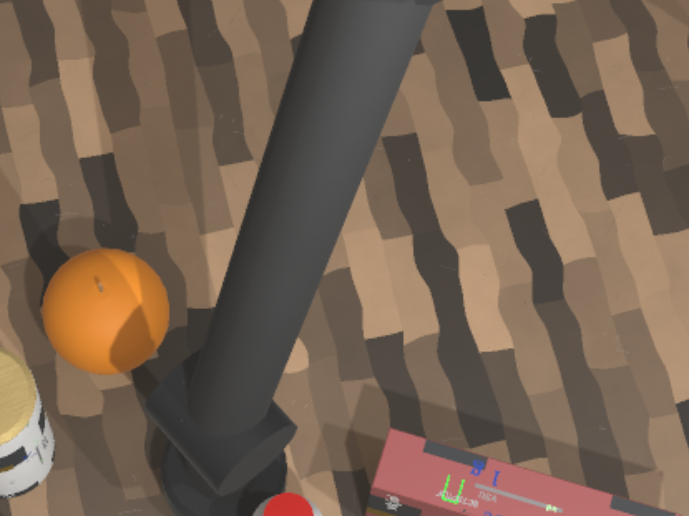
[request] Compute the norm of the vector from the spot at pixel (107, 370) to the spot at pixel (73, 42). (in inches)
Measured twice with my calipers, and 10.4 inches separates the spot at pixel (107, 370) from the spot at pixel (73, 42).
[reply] 10.4 inches
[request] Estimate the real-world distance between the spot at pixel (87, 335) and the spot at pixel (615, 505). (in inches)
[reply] about 13.6 inches
